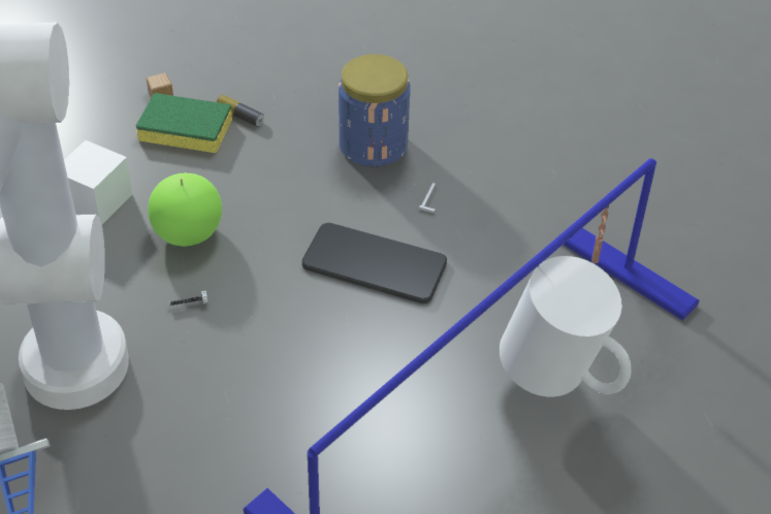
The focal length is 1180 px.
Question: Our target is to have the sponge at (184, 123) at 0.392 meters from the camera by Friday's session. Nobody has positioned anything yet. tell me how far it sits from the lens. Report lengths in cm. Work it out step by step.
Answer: True size ≈ 10.9 cm
Edge pixels: (142, 116), (226, 129)
Size in the image = sqrt((226 - 142)^2 + (129 - 116)^2) = 85 px
Depth = focal length * true size / size in the image = 1180 * 10.9 / 85 = 151.3 cm
